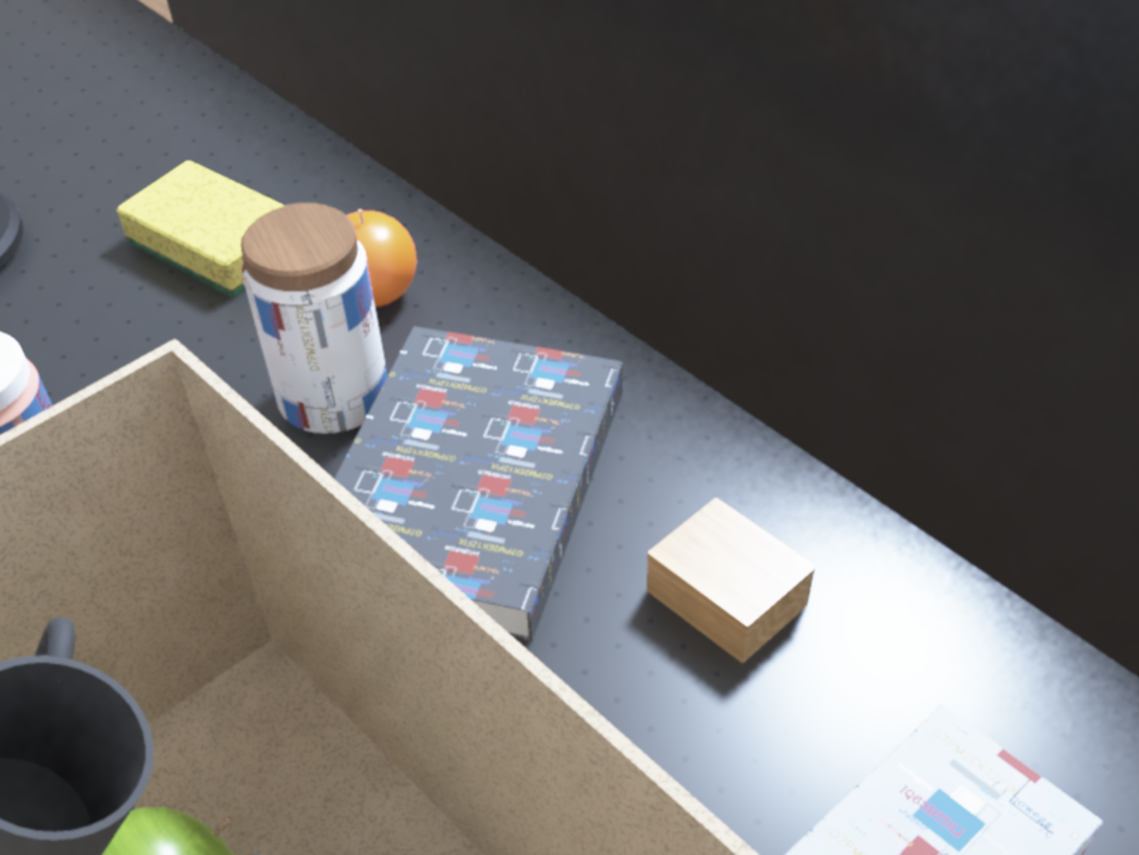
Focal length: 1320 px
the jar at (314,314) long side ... 14 centimetres
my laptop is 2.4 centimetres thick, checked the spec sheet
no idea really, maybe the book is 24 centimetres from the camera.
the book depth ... 80 centimetres
